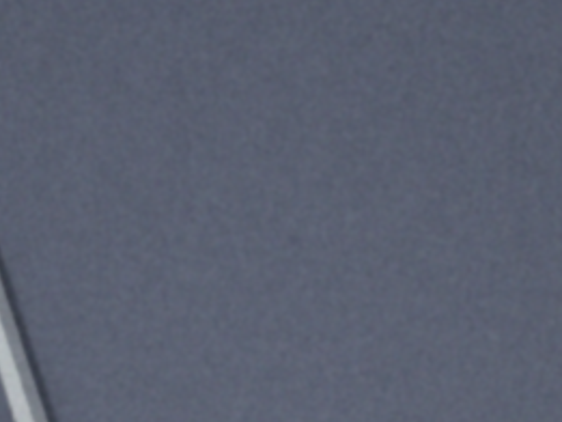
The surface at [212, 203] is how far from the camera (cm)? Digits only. 22
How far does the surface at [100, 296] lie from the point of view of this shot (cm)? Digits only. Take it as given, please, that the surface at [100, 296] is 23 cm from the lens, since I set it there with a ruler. 23
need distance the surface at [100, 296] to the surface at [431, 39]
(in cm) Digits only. 9
